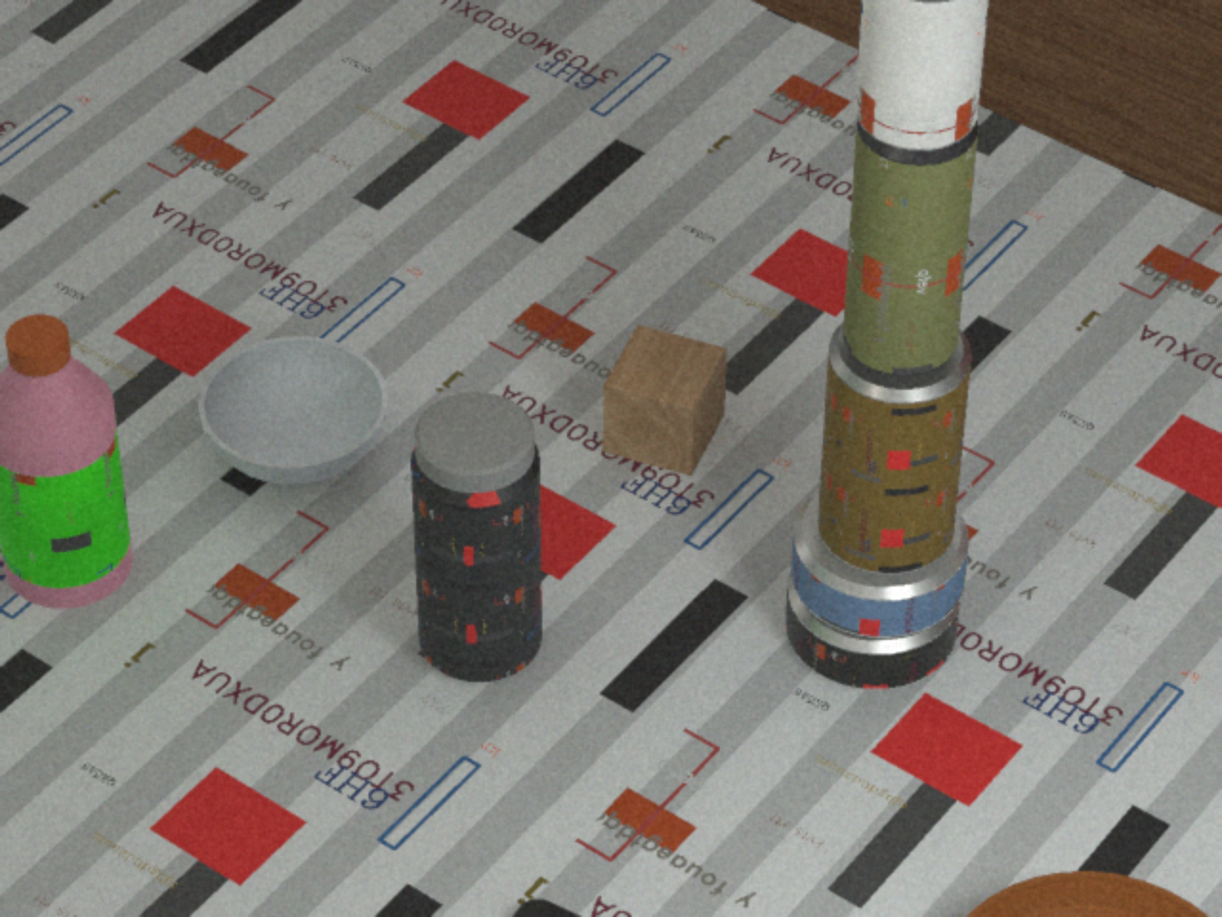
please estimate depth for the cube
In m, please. The camera is 1.91 m from the cube.
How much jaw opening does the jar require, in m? About 0.06 m.
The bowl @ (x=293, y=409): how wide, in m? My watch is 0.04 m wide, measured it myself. Somewhere near 0.1 m.
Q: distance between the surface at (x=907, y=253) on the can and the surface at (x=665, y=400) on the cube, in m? That's roughly 0.28 m.
